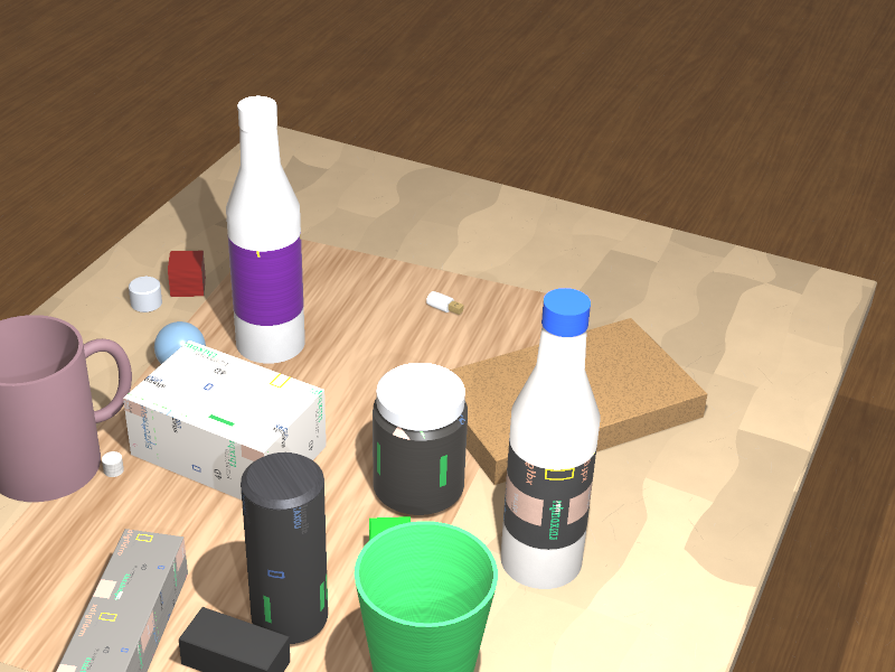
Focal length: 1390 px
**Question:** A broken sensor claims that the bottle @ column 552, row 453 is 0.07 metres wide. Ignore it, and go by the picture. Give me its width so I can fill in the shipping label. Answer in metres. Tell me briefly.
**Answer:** Looks like 0.058 metres.

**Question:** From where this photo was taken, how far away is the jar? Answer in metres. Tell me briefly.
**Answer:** 1.003 metres from the camera.

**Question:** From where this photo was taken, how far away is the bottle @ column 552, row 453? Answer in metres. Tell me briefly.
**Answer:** 0.922 metres from the camera.

